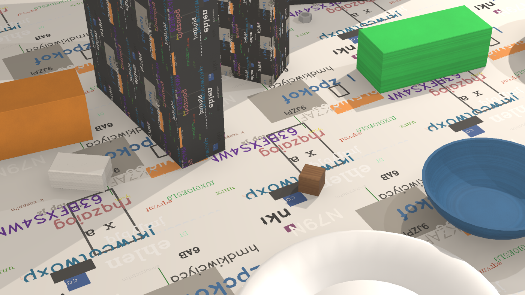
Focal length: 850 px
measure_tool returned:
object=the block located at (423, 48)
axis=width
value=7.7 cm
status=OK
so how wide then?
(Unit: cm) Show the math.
Physical span ~ 7.7 cm, as given
Answer: 7.7 cm
